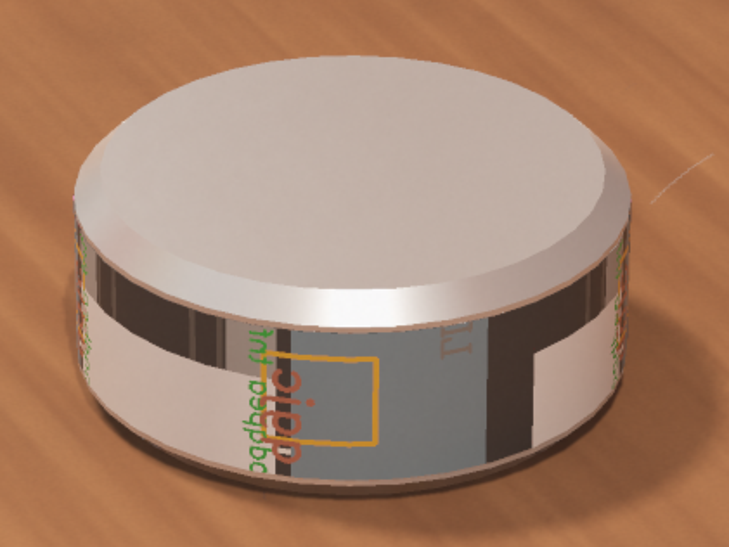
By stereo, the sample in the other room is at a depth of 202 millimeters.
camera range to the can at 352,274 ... 863 millimeters
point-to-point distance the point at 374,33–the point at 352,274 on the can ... 155 millimeters
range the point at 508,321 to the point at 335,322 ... 26 millimeters
